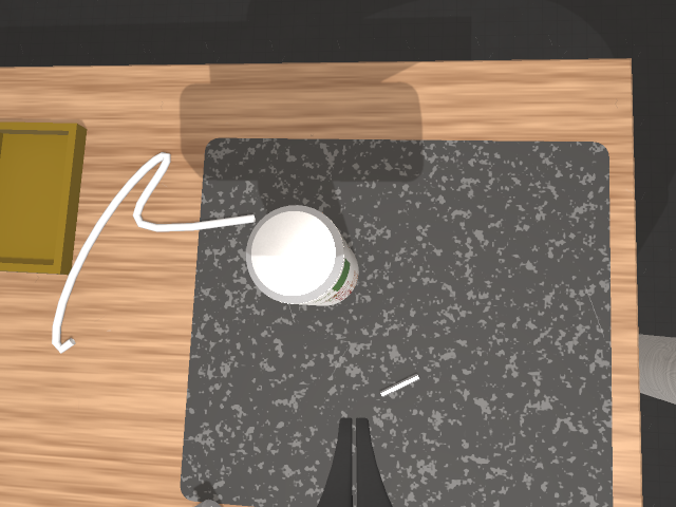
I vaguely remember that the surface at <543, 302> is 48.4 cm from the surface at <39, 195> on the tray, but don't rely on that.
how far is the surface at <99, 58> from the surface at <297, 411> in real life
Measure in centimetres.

135.8 centimetres

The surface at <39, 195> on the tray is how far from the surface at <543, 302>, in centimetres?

41.5 centimetres

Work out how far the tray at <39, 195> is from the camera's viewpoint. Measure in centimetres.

43.1 centimetres

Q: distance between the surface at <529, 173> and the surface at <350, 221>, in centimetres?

14.3 centimetres

